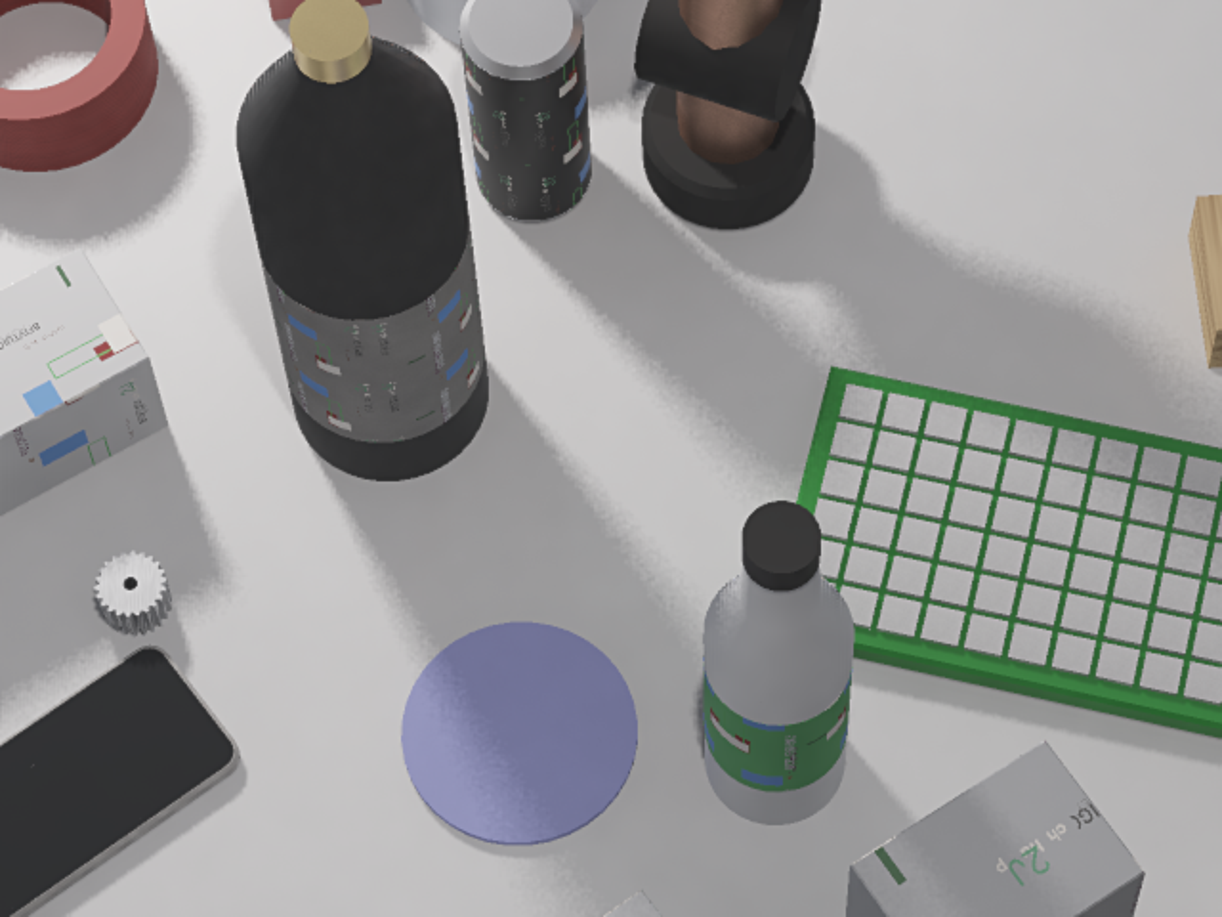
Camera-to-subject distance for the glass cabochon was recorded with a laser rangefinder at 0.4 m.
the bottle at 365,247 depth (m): 1.6
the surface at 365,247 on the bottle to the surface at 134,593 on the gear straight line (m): 0.2
